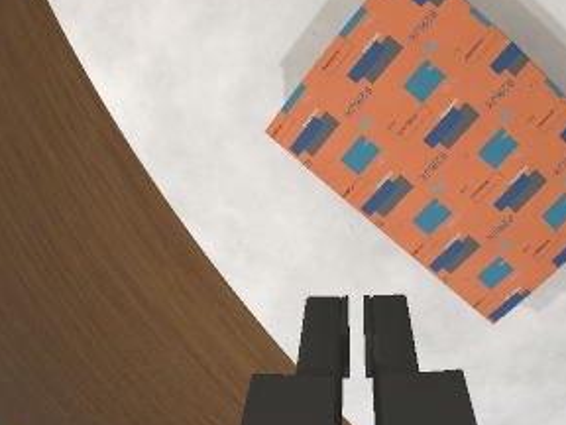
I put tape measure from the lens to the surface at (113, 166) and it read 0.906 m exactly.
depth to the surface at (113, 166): 0.906 m
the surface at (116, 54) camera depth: 0.219 m
